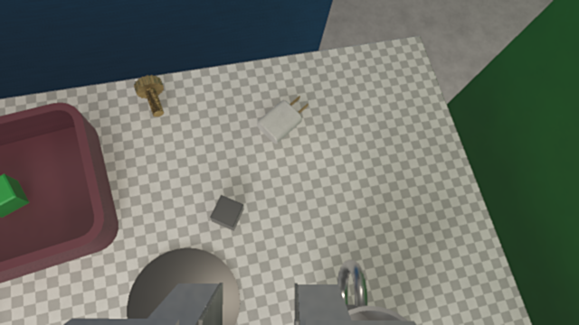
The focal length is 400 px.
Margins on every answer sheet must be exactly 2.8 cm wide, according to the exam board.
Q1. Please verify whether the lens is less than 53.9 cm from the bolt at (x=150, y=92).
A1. Yes.

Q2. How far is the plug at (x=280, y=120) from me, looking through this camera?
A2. Approximately 42.7 cm.

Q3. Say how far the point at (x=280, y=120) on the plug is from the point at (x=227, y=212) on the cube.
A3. Approximately 11.4 cm.

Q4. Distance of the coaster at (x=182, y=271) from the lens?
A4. Approximately 38.1 cm.

